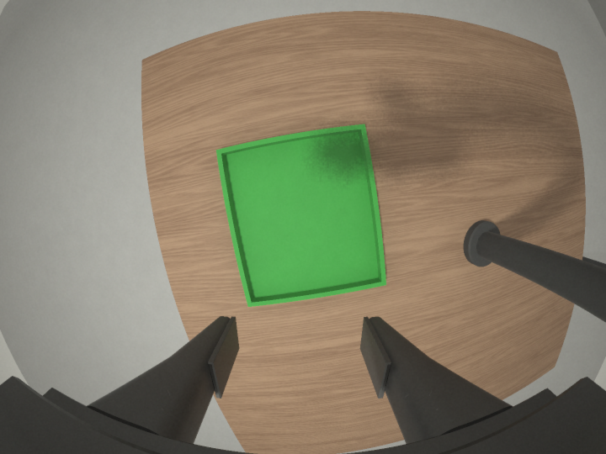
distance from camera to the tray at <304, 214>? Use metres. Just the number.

0.405

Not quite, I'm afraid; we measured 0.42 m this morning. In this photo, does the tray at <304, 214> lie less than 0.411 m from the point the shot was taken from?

no

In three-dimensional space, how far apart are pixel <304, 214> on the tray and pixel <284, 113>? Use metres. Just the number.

0.177

